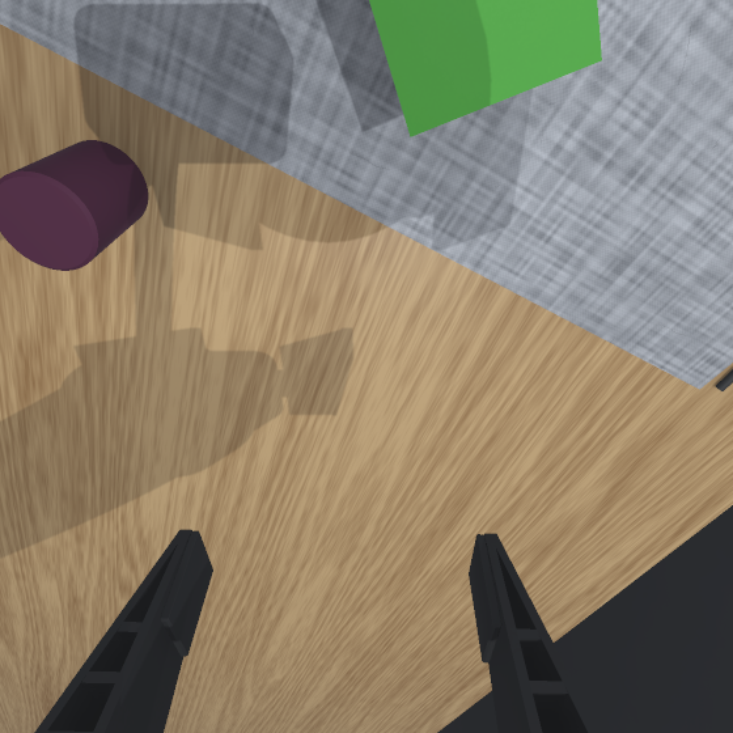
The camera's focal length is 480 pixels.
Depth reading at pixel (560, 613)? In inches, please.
15.8 in.
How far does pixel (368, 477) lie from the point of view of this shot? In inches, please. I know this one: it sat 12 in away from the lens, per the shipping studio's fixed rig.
12 in.
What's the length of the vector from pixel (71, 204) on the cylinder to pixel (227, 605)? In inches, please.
14.1 in.
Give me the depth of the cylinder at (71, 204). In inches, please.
6.2 in.
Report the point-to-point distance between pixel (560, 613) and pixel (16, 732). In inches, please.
27.8 in.
